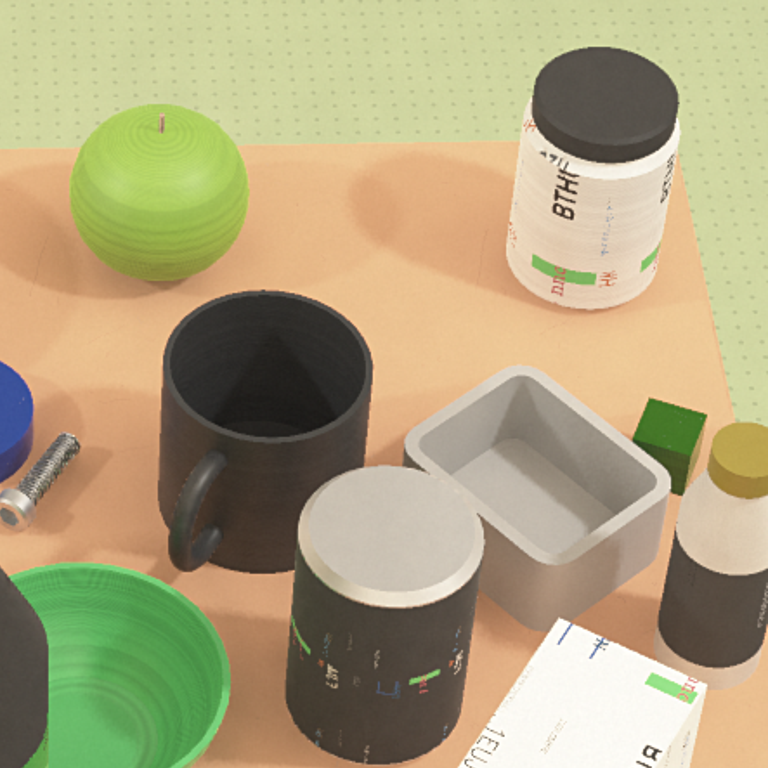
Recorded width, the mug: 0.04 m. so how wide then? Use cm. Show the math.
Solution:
Physical size = 4.0 cm (as stated)
So the width is 4.0 cm.
